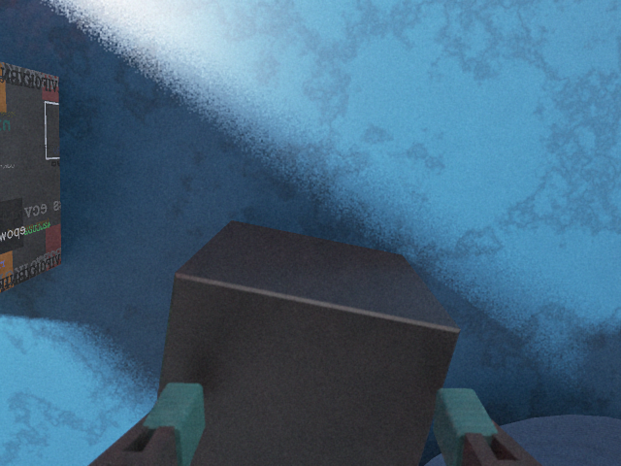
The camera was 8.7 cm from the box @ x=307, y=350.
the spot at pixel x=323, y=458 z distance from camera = 9.3 cm
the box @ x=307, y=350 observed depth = 8.7 cm
